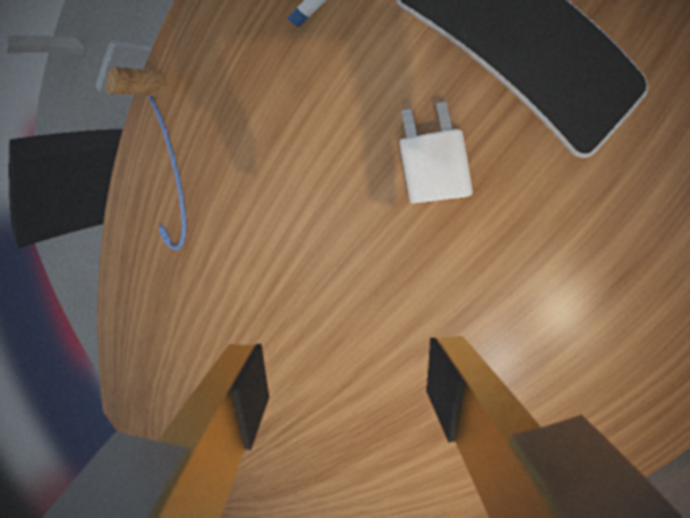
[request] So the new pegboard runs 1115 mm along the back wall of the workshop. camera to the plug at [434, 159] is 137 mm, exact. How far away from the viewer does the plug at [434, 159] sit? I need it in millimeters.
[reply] 137 mm.
